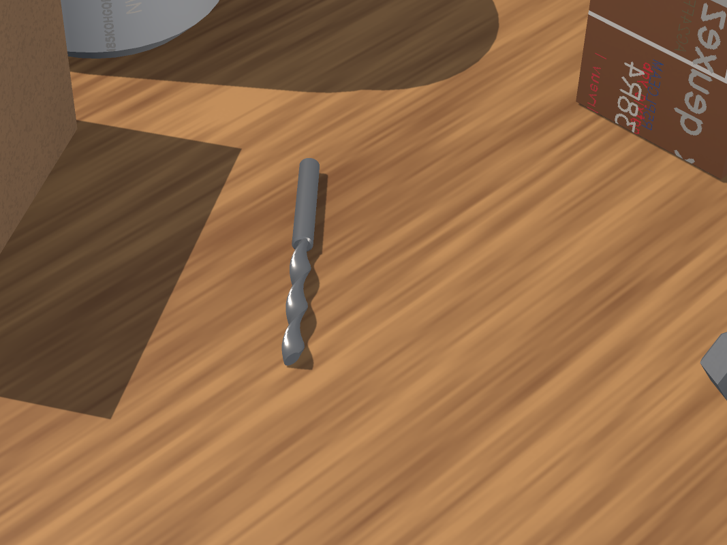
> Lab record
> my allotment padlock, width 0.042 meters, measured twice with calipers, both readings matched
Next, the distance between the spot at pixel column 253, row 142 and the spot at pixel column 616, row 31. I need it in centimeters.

8.3 centimetres

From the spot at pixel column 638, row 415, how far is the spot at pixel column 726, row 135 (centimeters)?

7.5 centimetres

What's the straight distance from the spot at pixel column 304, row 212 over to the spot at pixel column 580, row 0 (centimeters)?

11 centimetres

